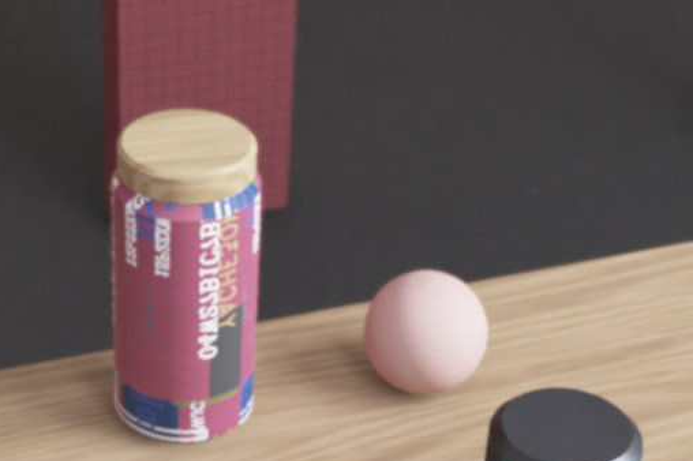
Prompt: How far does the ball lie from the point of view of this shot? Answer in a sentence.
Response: I'd say 33.7 inches.

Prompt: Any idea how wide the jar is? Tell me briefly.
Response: Just about 2.4 inches.

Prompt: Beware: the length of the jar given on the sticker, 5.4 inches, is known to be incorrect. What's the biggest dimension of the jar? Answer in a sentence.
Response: My estimate is 5.8 inches.

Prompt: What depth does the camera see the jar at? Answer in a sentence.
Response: It's about 31.4 inches away.

